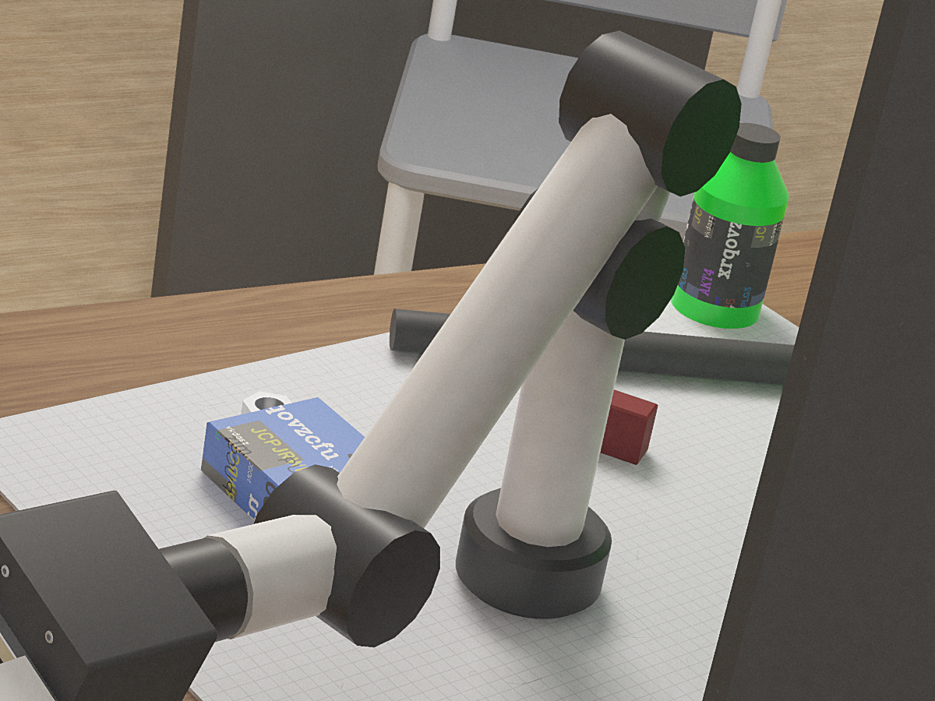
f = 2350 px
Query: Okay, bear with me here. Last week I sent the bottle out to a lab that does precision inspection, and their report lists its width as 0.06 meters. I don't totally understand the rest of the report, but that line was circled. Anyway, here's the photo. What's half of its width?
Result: 0.03 meters
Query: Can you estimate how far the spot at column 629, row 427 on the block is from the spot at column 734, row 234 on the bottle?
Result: Around 0.21 meters
